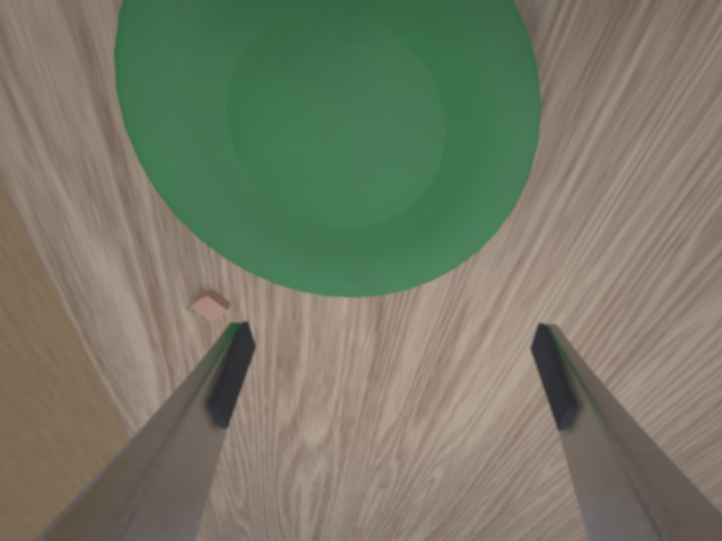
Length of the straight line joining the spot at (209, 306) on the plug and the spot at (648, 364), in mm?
roughly 380 millimeters
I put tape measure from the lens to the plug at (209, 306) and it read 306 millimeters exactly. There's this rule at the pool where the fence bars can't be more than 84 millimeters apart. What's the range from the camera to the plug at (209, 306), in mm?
306 millimeters
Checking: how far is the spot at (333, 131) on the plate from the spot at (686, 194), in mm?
roughly 206 millimeters
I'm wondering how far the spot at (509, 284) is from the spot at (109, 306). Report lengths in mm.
roughly 306 millimeters
